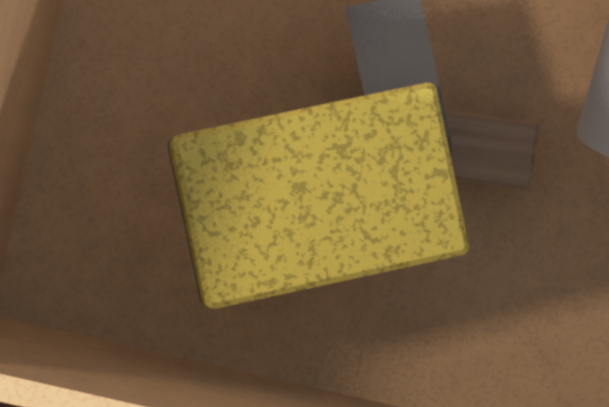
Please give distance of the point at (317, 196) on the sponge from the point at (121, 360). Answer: Approx. 3.7 inches.
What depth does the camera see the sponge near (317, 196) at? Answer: Approx. 39.5 inches.
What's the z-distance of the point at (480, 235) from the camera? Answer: Approx. 43.2 inches.
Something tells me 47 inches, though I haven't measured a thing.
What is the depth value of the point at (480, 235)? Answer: Approx. 43.2 inches.
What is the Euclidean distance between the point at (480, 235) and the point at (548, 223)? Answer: Approx. 1 inch.
